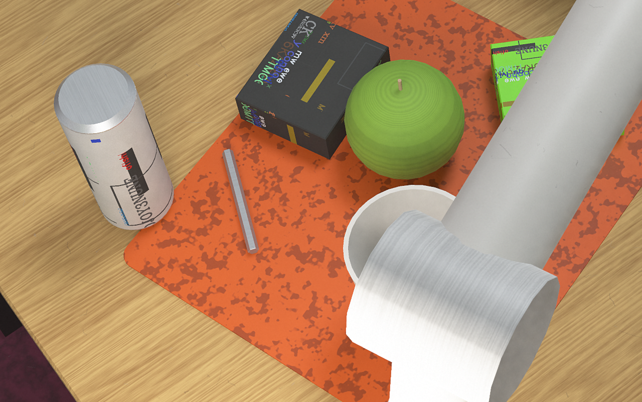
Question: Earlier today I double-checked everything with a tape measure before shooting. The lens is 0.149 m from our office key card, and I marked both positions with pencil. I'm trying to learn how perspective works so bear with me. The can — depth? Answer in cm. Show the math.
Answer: Real size ~ 5.2 cm
Opposite edges: (78, 161), (152, 132)
Size in pixels = sqrt((152 - 78)**2 + (161 - 132)**2) = 79 px
Focal length ~ 1600 px
Distance from the camera = focal length * real size / size in pixels = 1600 * 5.2 / 79 = 105.3 cm
